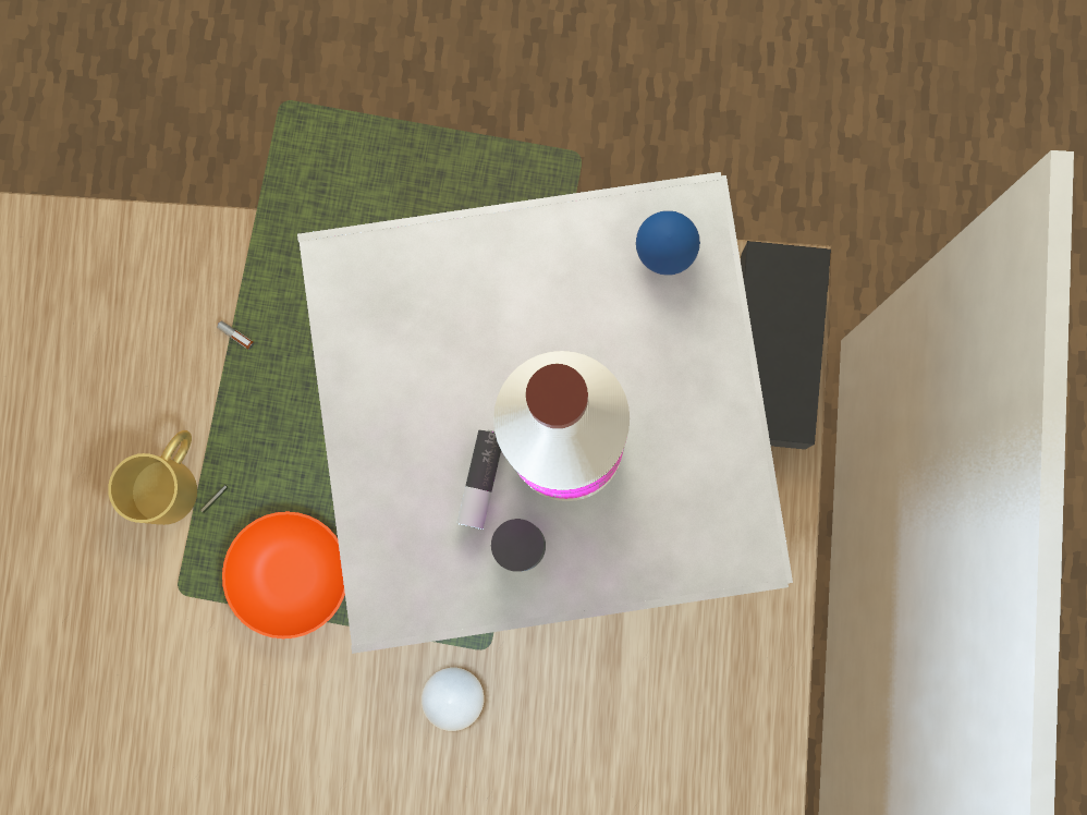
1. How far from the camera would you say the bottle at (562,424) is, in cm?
70.1 cm
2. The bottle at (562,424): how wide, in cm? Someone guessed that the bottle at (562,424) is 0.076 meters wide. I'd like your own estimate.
7.9 cm
